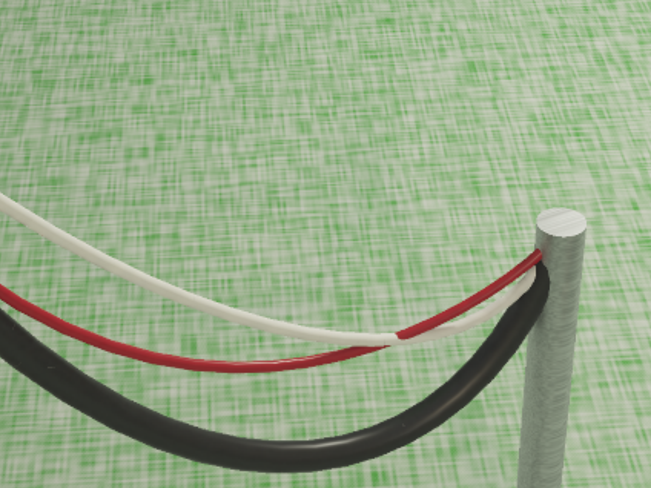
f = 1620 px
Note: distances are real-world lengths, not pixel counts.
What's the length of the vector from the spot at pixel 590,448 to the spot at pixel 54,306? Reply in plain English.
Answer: Around 313 millimeters.
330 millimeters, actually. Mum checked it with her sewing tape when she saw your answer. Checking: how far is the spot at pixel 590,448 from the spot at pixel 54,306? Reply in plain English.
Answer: Based on your figure, 330 millimeters.
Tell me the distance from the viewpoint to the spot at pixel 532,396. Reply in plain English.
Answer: Depth: 705 millimeters.
